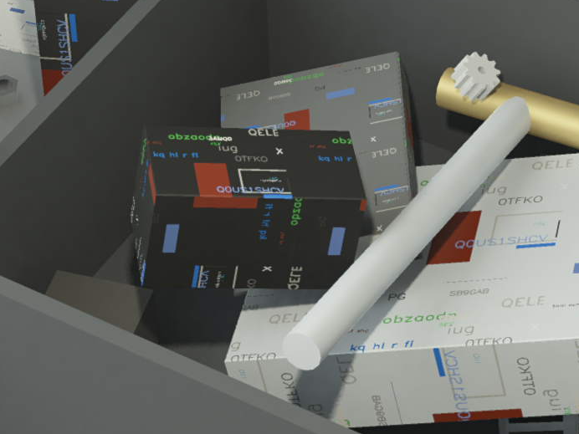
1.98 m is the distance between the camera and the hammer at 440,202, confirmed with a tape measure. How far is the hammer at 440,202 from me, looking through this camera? 1.98 m.
